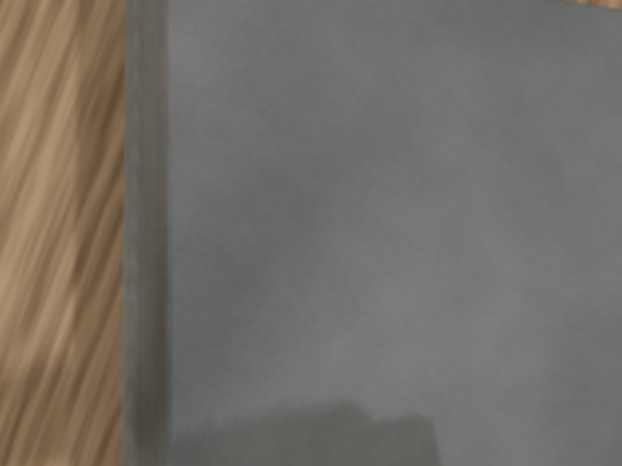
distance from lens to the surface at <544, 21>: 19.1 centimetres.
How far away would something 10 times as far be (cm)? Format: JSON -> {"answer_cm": 191}
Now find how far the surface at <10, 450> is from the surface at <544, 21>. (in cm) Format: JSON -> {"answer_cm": 14.5}
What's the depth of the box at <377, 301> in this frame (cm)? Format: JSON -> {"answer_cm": 17}
